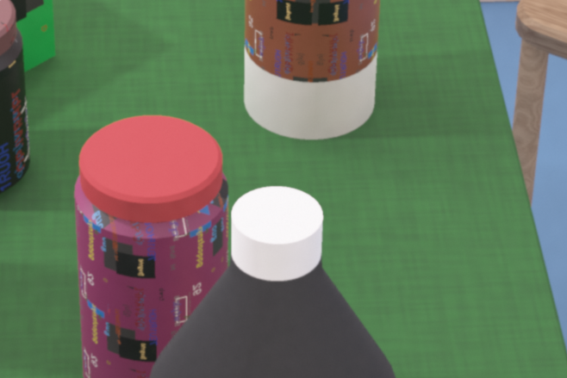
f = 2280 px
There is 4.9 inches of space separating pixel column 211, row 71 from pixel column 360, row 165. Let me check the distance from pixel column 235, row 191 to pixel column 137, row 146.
8.8 inches
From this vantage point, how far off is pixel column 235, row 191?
50 inches
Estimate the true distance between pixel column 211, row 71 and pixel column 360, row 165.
4.9 inches
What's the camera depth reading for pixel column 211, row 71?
53.5 inches
